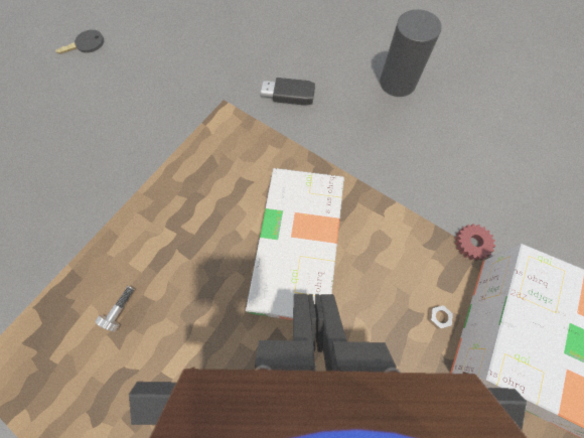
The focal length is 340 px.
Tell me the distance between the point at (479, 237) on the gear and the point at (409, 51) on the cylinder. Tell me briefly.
About 14.4 cm, straight-line.
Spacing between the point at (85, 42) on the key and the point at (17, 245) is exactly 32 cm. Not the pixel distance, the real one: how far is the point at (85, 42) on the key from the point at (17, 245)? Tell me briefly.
Straight line: 32 cm.
